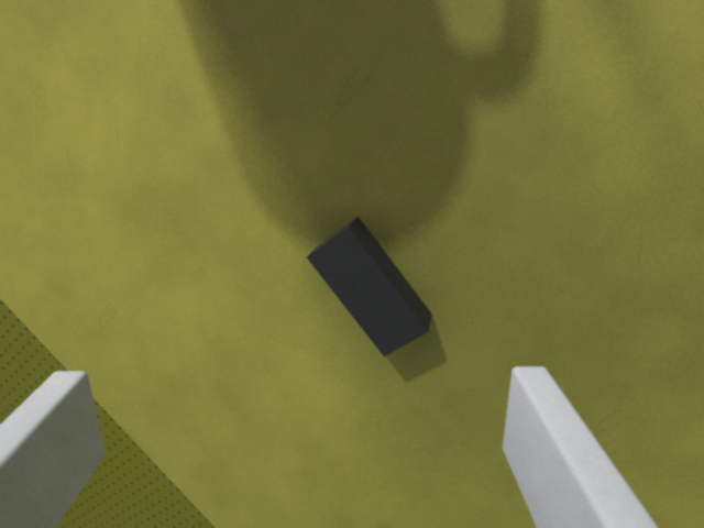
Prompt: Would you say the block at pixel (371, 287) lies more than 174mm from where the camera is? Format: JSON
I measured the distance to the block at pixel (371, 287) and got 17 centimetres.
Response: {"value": false}

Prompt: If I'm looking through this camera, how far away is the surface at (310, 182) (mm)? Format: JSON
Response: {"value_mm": 178}

